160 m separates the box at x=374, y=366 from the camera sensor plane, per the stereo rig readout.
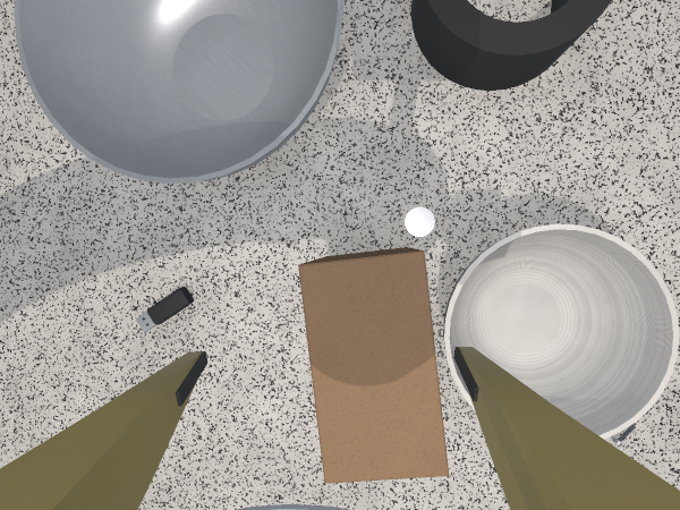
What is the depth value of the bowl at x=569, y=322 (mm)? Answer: 243 mm.
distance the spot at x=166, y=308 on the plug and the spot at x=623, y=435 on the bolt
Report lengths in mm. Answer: 334 mm.
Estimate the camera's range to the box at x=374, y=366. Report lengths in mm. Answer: 160 m can't be right. It looks like about 165 mm.
